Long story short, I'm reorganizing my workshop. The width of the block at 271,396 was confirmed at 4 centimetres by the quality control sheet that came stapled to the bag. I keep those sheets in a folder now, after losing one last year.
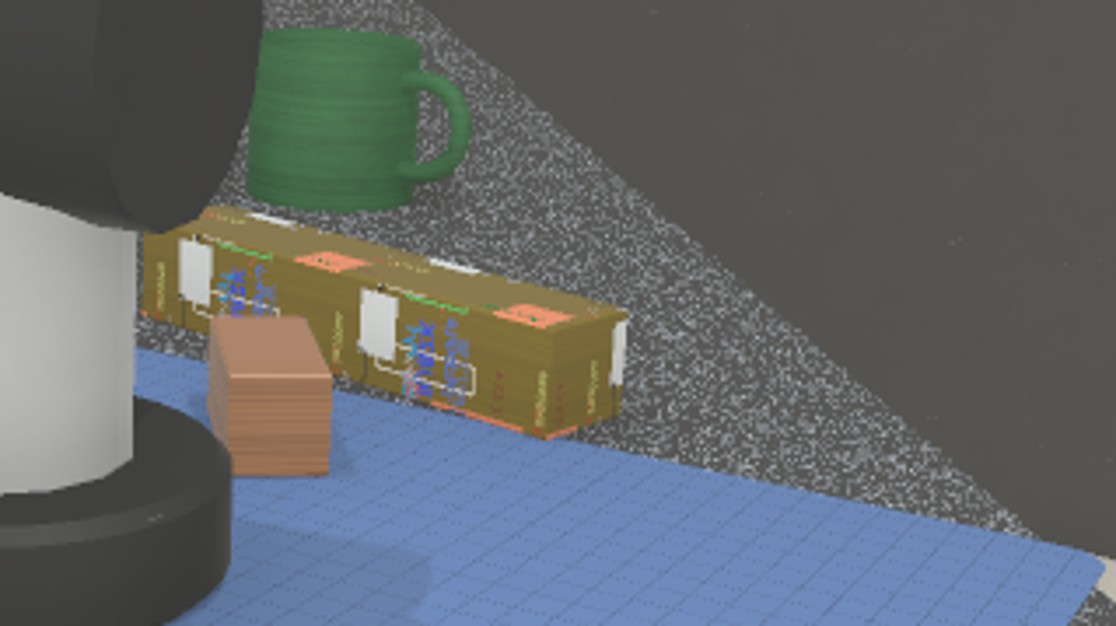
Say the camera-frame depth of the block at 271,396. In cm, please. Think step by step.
Actual size: about 4.0 cm (given)
Edges: (208, 396), (330, 396)
Size in the image = 330 - 208 = 122 px
Focal length: about 2250 px
Distance = focal length * actual size / size in the image = 2250 * 4.0 / 122 = 73.8 cm
